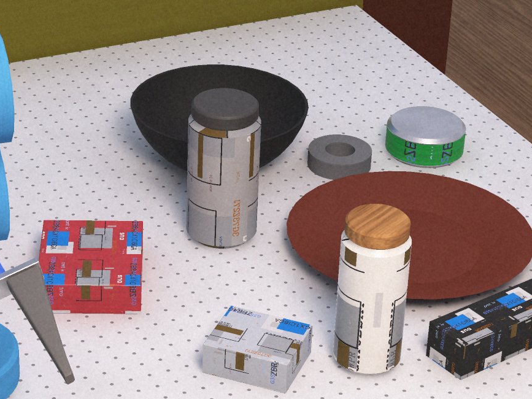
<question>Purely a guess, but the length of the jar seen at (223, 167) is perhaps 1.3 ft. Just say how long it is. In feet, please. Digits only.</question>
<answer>0.5</answer>
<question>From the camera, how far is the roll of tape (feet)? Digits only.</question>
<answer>6.2</answer>
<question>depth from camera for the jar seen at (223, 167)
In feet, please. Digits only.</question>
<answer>5.5</answer>
